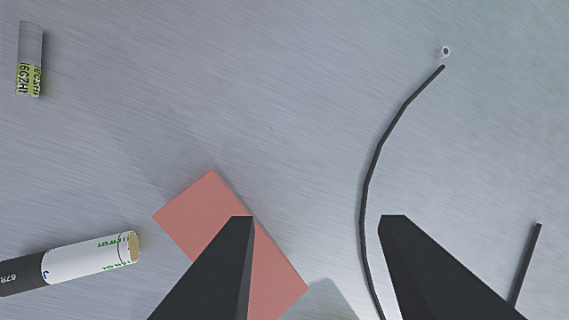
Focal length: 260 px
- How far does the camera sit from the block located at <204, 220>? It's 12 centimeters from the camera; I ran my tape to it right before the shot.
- 12 centimeters
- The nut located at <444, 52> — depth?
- approx. 20.2 centimeters
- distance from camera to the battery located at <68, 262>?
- approx. 12.4 centimeters
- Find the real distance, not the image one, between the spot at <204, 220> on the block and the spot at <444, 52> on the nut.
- approx. 21.5 centimeters
